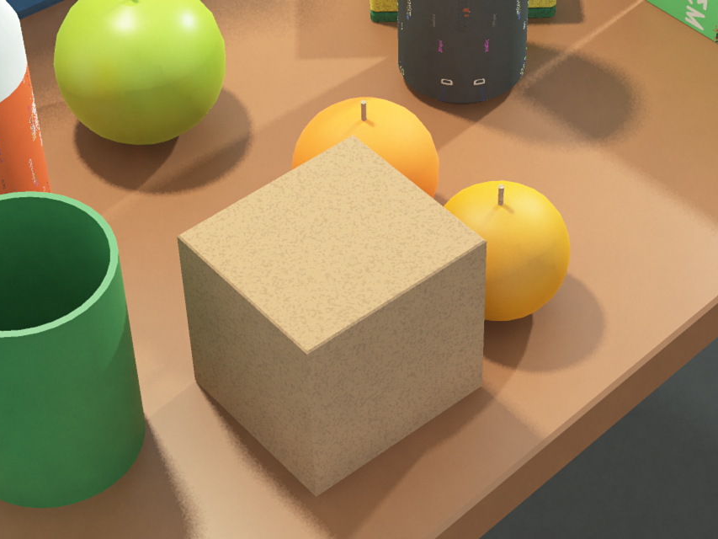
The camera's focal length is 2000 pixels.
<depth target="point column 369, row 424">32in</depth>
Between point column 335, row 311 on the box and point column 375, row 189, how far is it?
Approx. 2.7in
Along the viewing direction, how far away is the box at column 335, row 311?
Approx. 30.2in
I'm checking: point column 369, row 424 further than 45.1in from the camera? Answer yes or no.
No
